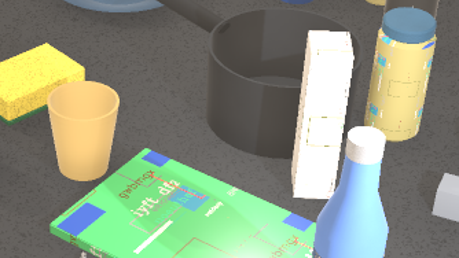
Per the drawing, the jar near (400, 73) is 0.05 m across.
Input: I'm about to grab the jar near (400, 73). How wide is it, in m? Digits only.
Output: 0.05
